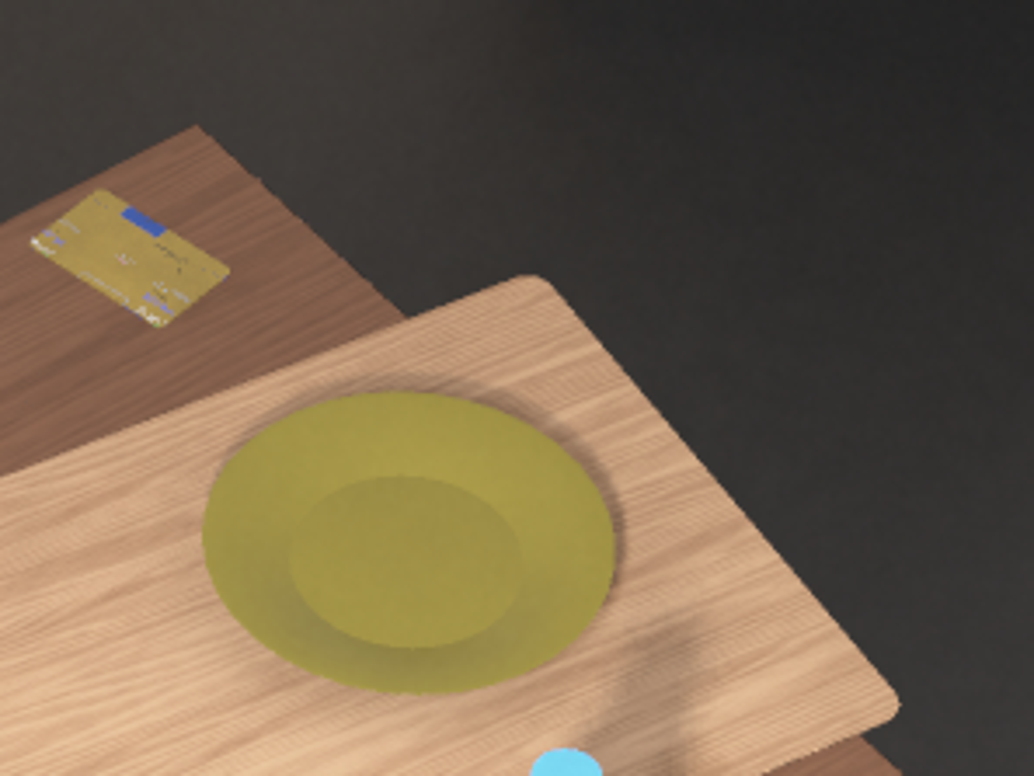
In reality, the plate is 0.19 m wide.
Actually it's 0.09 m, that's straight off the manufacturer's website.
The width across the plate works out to 0.09 m.
